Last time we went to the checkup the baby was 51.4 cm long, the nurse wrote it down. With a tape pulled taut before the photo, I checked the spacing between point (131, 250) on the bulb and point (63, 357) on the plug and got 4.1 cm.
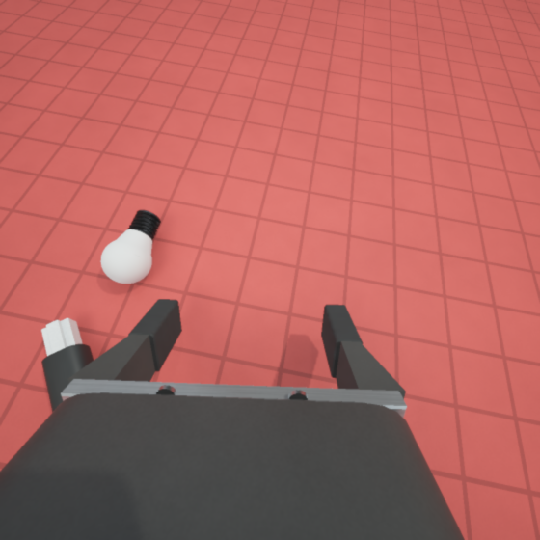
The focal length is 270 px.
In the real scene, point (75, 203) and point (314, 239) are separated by 11.3 cm, point to point.
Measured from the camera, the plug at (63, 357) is 8.8 cm away.
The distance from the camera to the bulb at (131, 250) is 10 cm.
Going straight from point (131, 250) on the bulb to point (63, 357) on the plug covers 4.1 cm.
